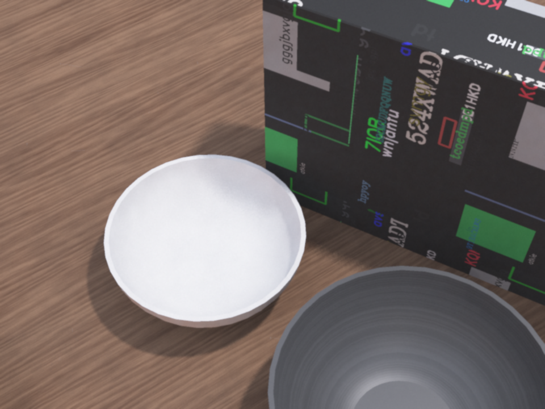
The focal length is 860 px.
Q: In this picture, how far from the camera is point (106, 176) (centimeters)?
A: 64 cm, roughly.
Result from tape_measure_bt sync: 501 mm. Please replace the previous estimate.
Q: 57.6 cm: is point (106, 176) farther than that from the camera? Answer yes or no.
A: No
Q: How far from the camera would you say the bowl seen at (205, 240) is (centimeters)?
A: It's 47 cm away.
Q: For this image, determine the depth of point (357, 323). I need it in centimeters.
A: That's 41.9 cm.
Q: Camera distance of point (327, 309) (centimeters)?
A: 40.7 cm from the camera.
